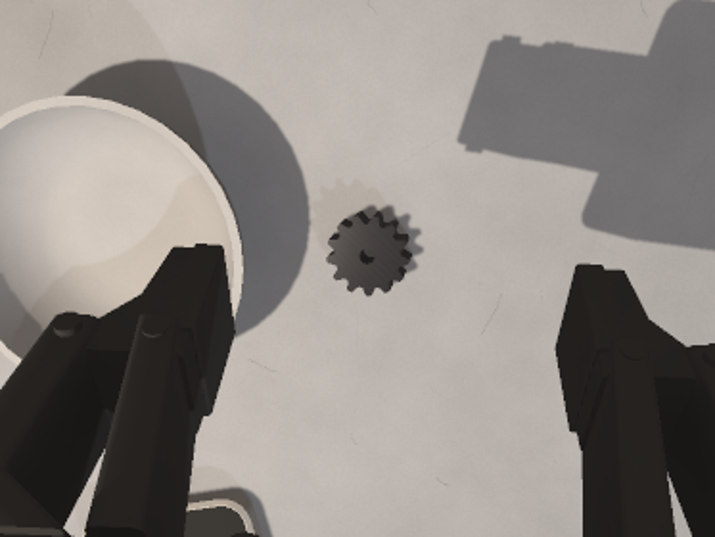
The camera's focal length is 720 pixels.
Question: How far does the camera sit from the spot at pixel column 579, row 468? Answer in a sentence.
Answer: The z-distance from the camera to the spot at pixel column 579, row 468 is 0.263 m.

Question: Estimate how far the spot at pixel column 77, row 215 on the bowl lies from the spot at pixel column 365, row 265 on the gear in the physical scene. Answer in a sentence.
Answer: Measured in 3D, the distance from the spot at pixel column 365, row 265 on the gear to the spot at pixel column 77, row 215 on the bowl is 0.106 m.

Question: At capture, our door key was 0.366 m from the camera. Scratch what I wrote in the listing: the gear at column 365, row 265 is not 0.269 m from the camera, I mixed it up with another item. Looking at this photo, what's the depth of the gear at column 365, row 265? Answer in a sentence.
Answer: The gear at column 365, row 265 is at a depth of 0.247 m.

